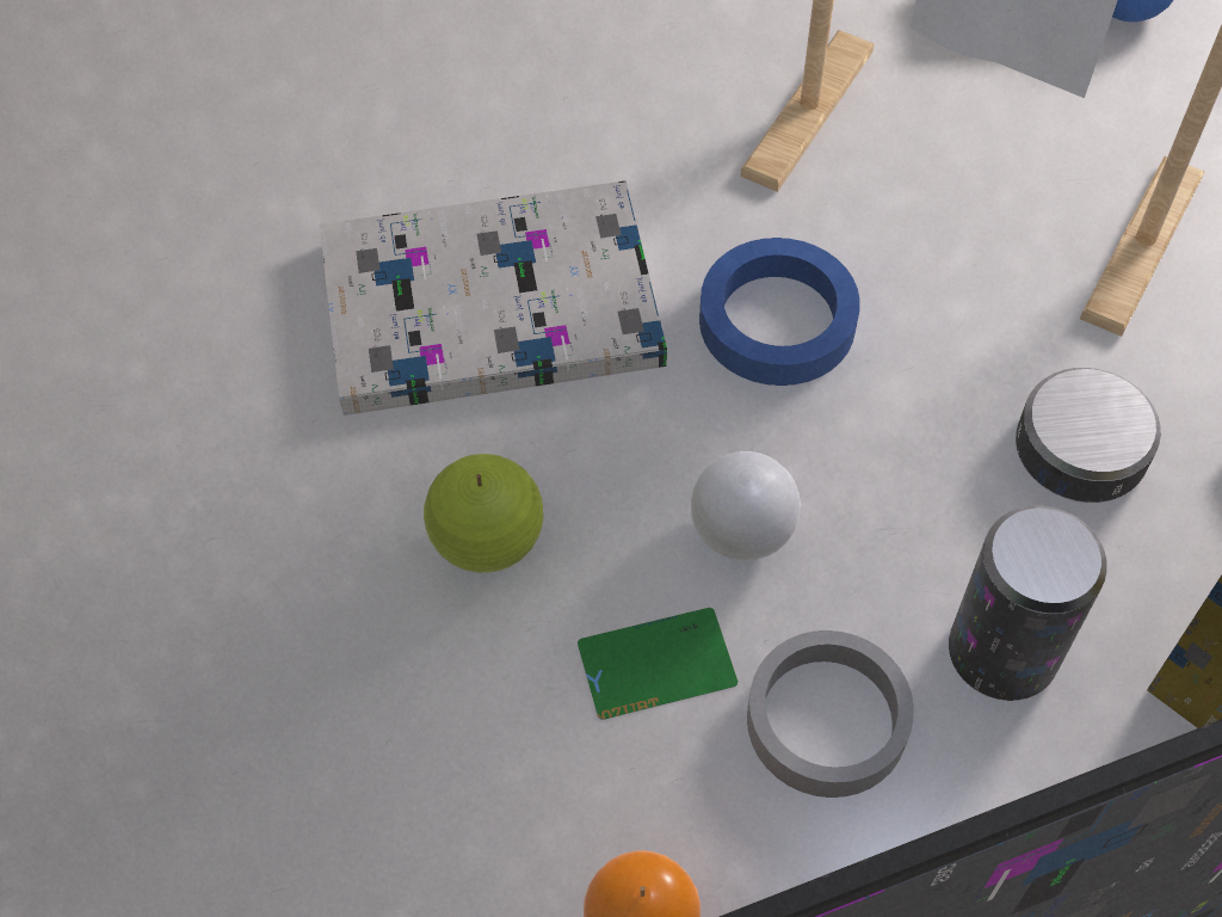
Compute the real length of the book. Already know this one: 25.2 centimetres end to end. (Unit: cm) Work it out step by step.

Real size ≈ 25.2 cm (as stated)
No estimate is needed, so the answer is 25.2 cm.
